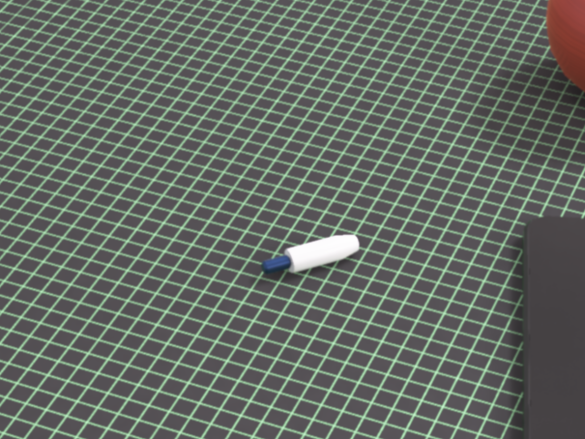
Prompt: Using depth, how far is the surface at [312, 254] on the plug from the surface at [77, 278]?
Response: roughly 90 millimetres

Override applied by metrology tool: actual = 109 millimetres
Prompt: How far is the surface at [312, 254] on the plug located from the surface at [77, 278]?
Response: 109 millimetres

